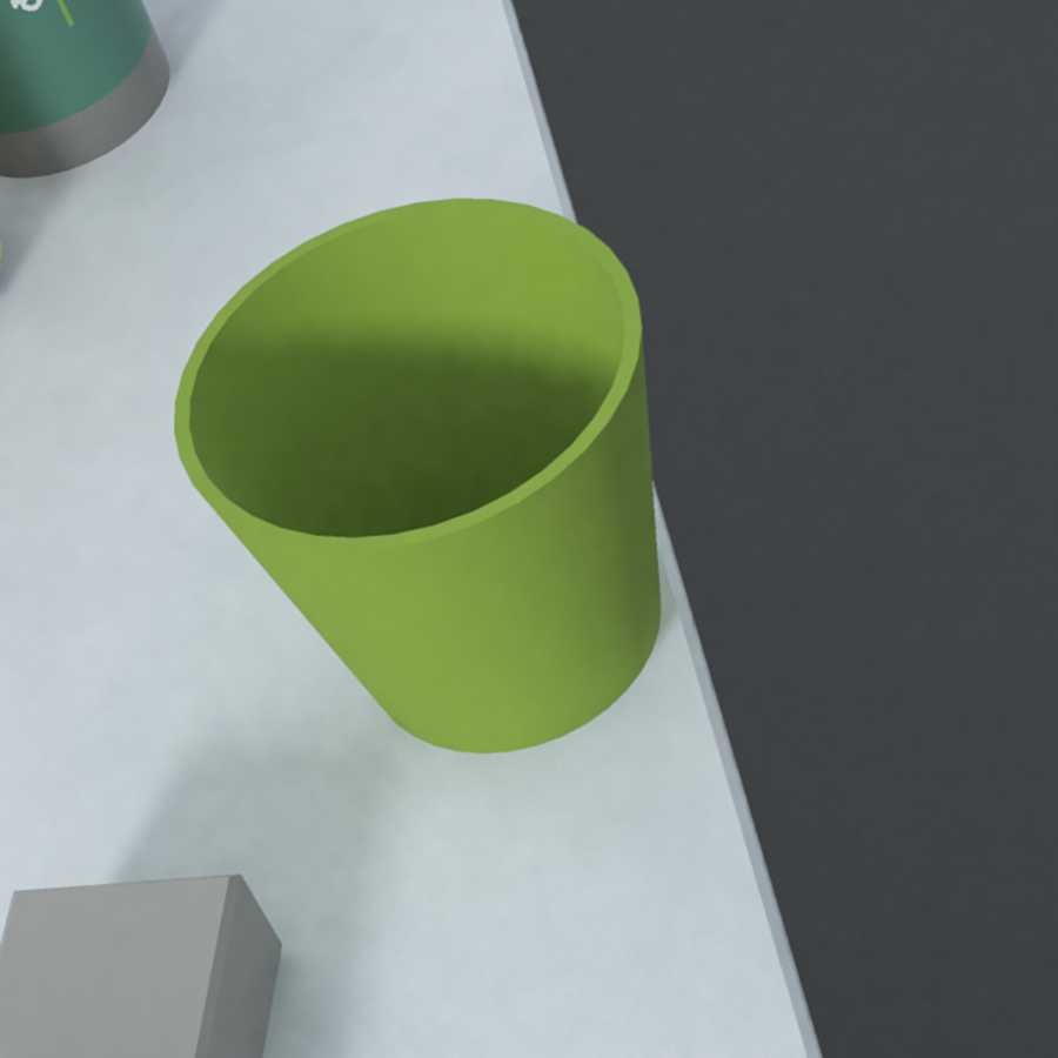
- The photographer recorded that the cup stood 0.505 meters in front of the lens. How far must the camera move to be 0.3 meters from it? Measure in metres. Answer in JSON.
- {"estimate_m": 0.205}
